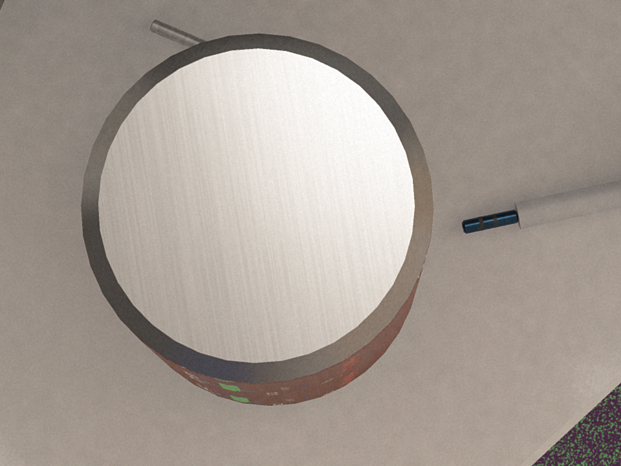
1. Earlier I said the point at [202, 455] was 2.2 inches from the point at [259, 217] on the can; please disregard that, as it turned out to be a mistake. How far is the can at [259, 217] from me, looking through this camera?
21.3 inches
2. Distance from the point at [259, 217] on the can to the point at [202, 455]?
4.8 inches
